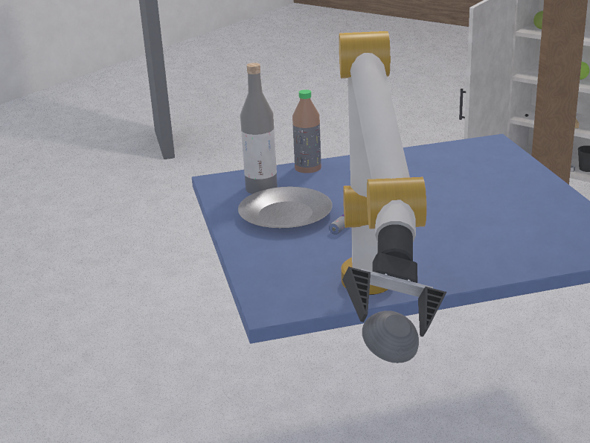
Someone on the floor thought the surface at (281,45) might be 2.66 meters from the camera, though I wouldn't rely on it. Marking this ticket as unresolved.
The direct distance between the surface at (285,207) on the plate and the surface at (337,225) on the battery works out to 0.18 meters.
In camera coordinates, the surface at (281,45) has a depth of 5.49 meters.
